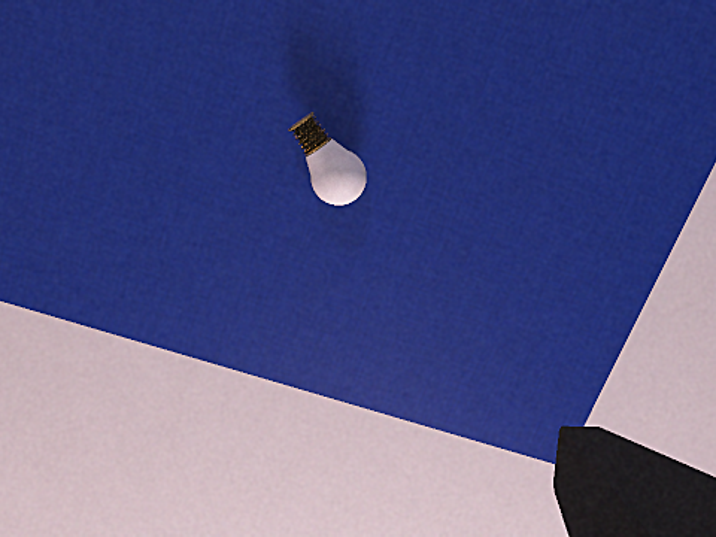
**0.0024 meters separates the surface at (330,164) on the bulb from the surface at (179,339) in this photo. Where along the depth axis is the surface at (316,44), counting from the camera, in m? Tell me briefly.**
About 0.352 meters from the camera.

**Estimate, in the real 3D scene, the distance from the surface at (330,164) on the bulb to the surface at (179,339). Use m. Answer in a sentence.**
Roughly 0.143 meters. The 0.0024 meters figure must have the wrong number or unit.

